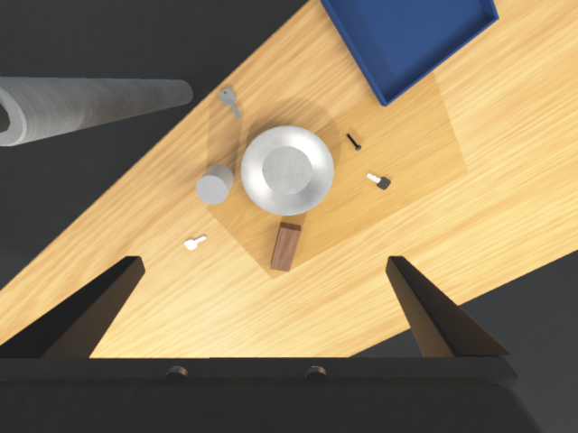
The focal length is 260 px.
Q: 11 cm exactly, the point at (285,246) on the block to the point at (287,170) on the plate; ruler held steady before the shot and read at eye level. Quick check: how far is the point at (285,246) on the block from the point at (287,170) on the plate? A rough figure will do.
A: Measured in 3D, the distance from the point at (285,246) on the block to the point at (287,170) on the plate is 11 cm.
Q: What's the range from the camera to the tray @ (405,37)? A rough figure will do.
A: Relative to the camera, the tray @ (405,37) sits at a depth of 27 cm.
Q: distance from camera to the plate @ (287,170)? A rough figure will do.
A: The depth at the plate @ (287,170) is 33 cm.
